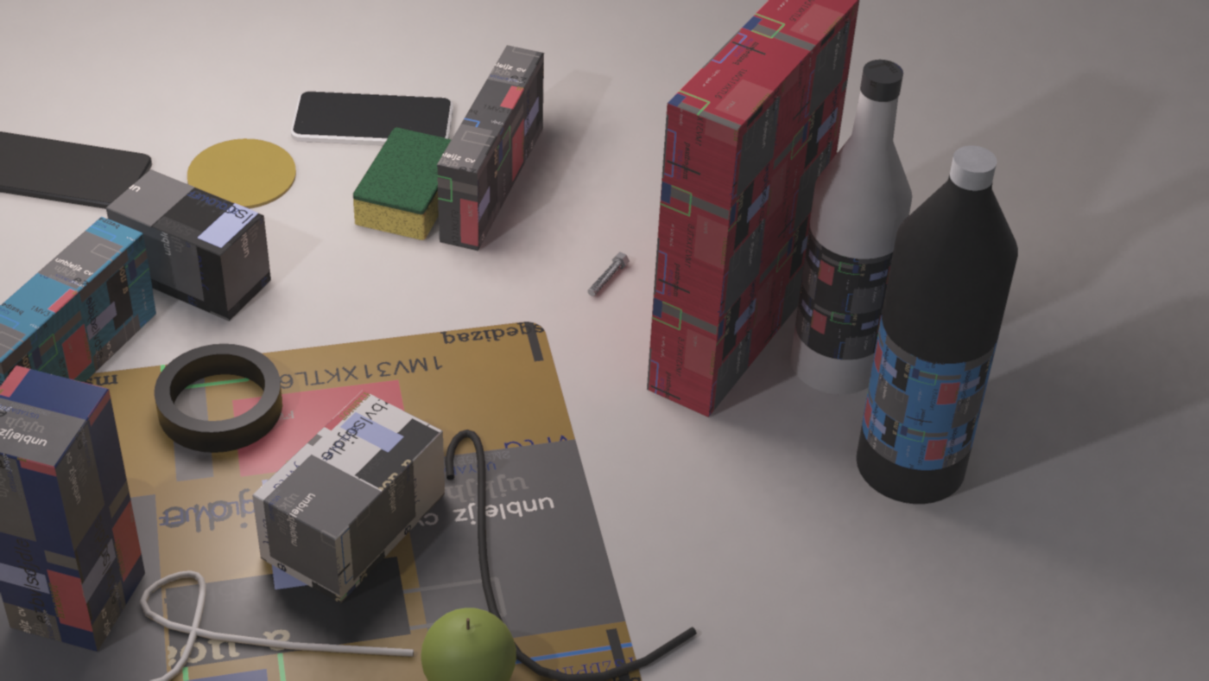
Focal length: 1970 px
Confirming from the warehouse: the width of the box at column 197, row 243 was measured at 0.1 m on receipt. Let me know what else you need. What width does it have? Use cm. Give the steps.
Physical size = 10.0 cm (as stated)
No estimate is needed, so the answer is 10.0 cm.
